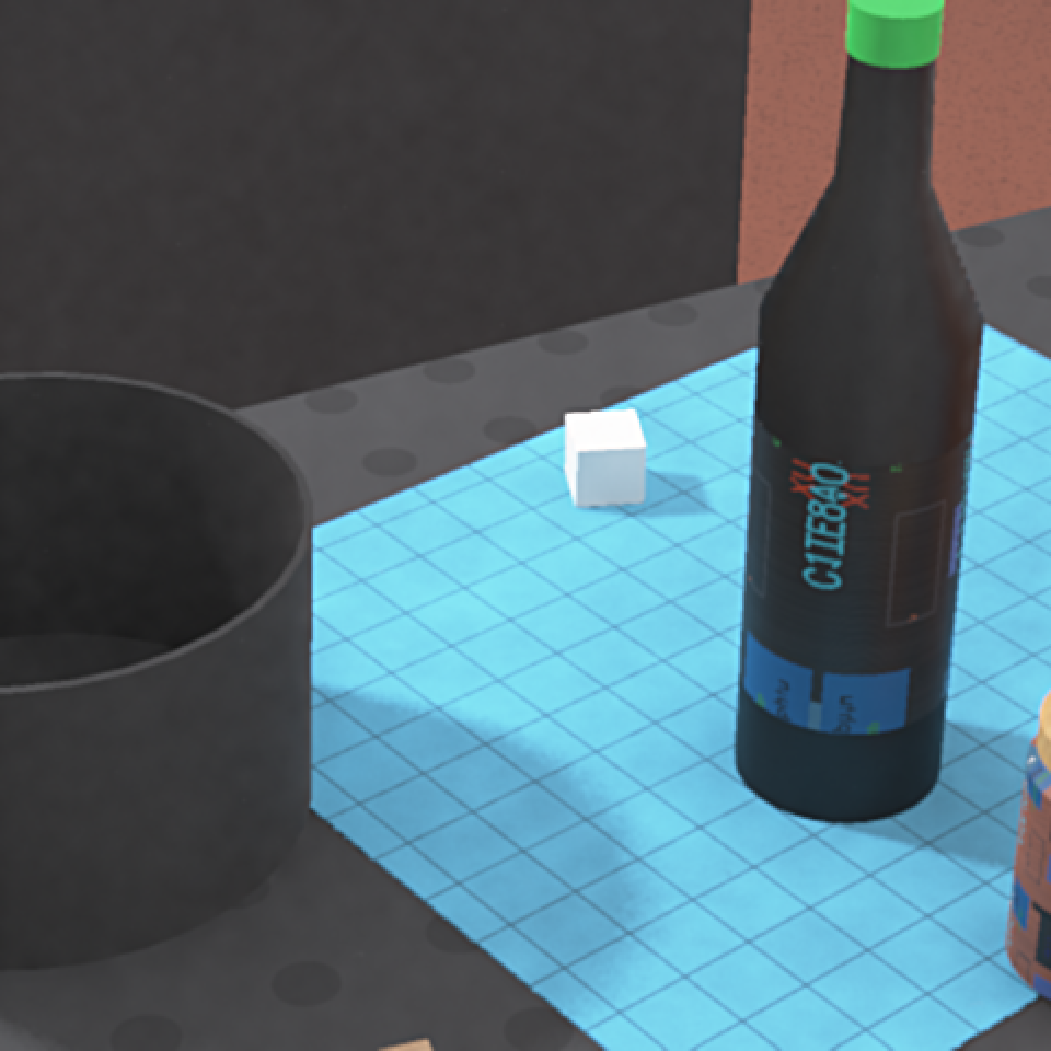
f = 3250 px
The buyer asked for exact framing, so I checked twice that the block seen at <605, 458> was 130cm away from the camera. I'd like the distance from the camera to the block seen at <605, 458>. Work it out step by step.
Distance = 130.0 cm (as stated)
No estimate is needed, so the answer is 130.0 cm.
